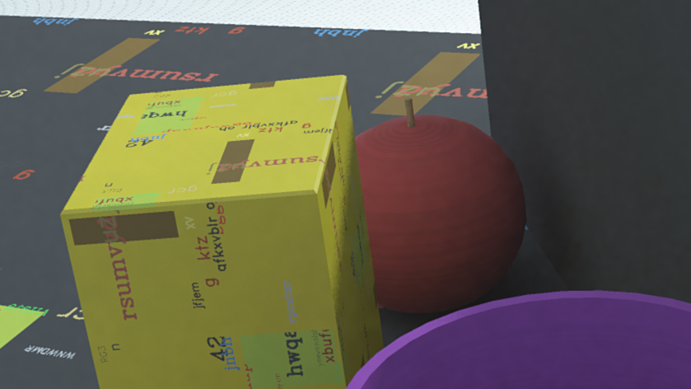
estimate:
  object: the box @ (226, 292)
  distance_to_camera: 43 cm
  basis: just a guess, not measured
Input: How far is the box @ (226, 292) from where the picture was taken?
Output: 38.1 cm.
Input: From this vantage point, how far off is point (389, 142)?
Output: 53.7 cm.
